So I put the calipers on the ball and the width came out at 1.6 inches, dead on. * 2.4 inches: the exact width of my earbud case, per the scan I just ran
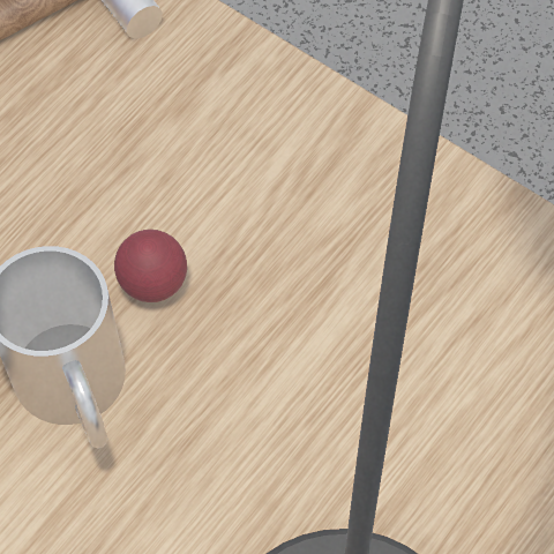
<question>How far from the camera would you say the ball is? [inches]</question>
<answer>32.4 inches.</answer>
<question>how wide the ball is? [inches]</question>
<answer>1.6 inches.</answer>
